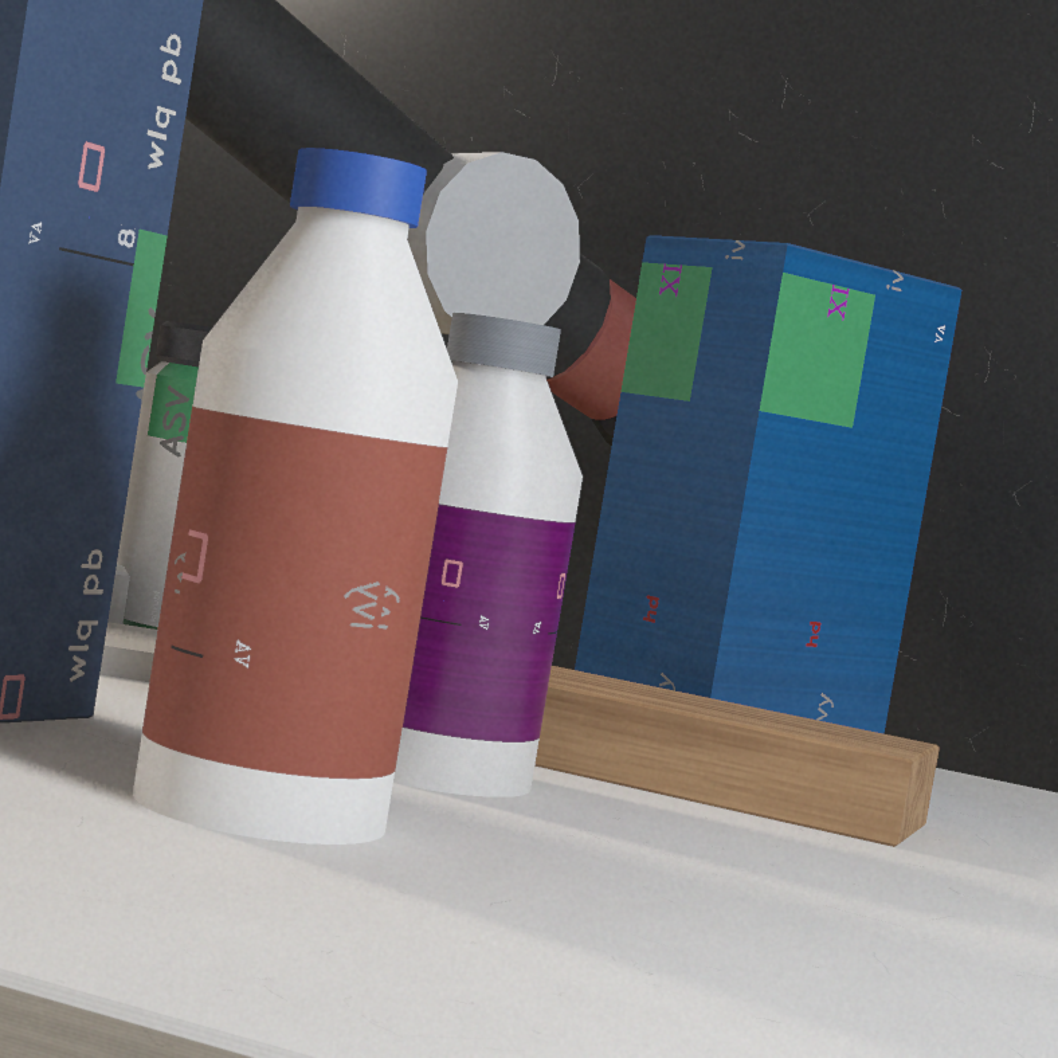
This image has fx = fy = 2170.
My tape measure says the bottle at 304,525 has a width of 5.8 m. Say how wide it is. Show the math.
5.8 m can't be right, so I'll go by the picture.
Depth ≈ 49.1 cm
Opposite edges: (182, 475), (435, 516)
Span in the image = √((435 − 182)² + (516 − 475)²) = 256 px
Actual span = depth × span in the image / focal length = 49.1 × 256 / 2170 = 5.8 cm
